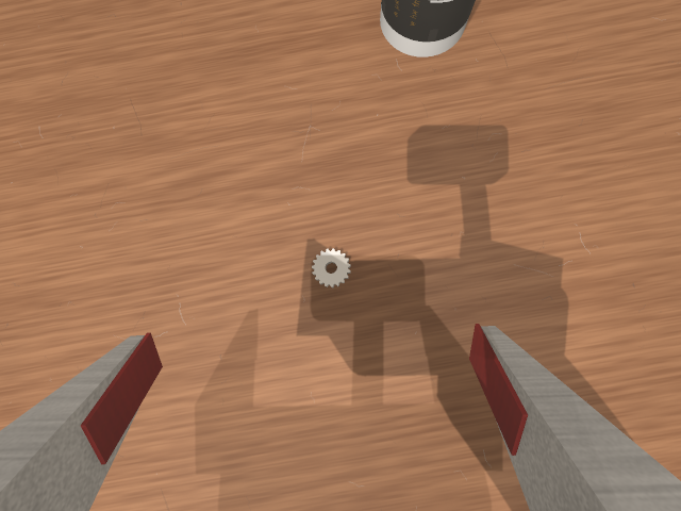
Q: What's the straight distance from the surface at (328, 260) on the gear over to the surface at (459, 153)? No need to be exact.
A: 12 cm
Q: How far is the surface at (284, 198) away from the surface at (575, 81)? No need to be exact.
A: 22 cm
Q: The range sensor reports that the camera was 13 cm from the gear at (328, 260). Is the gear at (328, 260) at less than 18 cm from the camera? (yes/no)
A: yes
